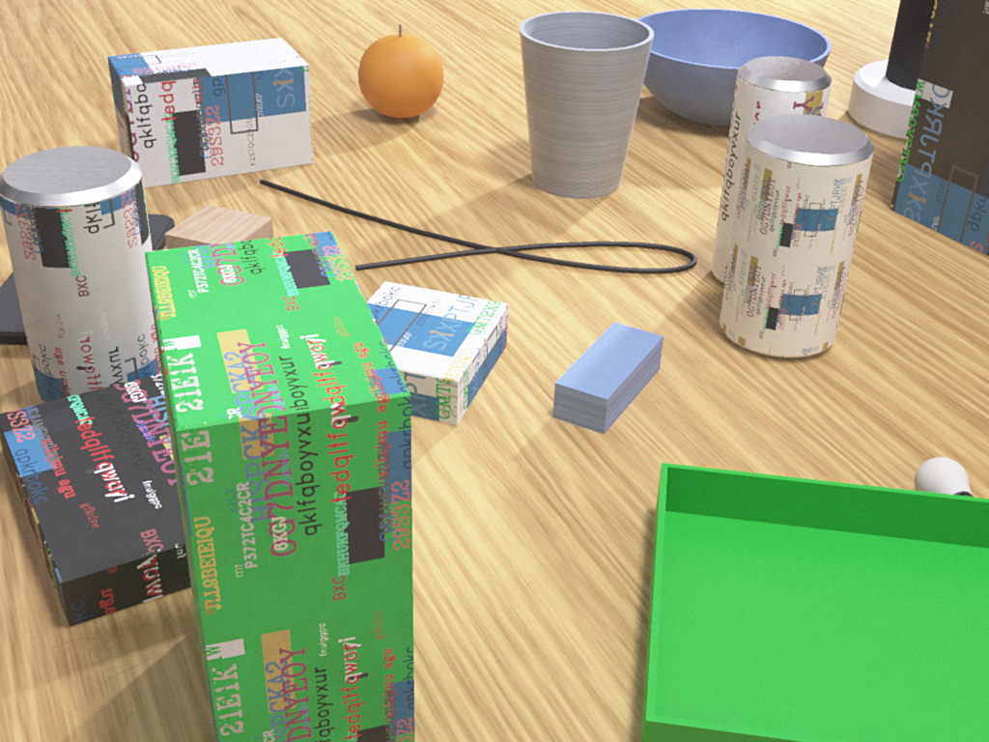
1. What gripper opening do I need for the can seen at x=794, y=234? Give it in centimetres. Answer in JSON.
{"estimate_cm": 6.4}
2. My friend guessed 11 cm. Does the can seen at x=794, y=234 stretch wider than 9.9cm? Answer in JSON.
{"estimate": false}
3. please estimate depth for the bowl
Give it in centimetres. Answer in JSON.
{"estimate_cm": 106}
